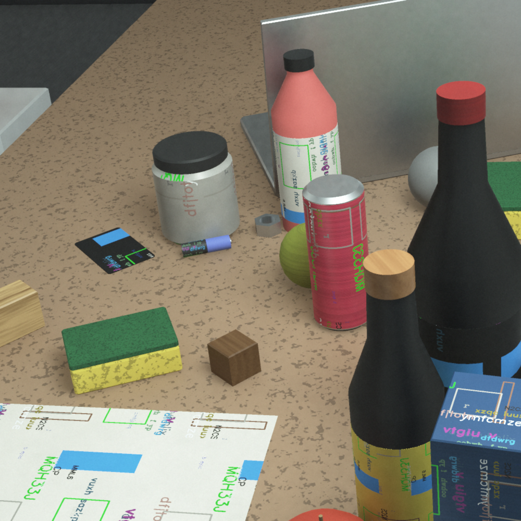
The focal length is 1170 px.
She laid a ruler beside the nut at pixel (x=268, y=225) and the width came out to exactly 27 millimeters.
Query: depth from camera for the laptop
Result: Roughly 1283 millimeters.
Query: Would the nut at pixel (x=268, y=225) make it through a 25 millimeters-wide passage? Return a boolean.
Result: False
